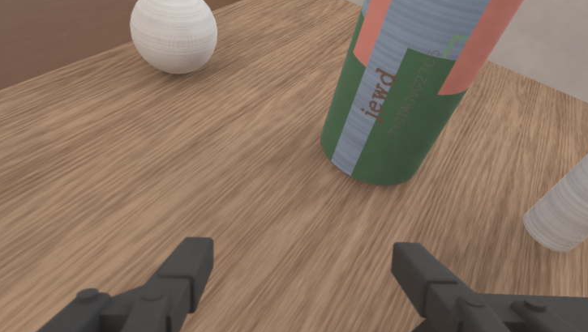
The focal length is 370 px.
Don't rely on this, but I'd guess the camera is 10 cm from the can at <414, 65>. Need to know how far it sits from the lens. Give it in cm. 16.4
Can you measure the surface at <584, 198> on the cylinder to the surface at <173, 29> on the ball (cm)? 24.8
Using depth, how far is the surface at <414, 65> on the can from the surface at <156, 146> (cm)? 14.5
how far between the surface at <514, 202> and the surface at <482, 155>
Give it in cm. 4.4
